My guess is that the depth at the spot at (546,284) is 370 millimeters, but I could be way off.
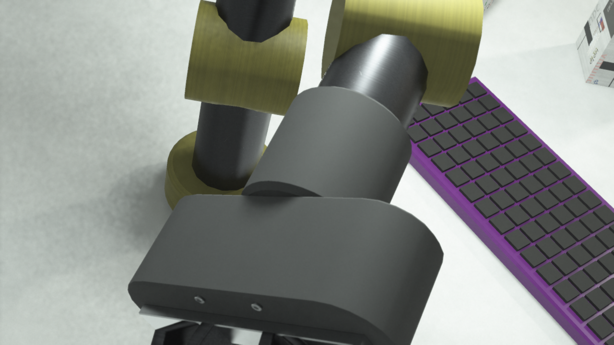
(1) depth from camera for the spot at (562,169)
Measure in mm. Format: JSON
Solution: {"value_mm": 793}
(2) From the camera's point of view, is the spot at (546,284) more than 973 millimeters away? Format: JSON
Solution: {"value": false}
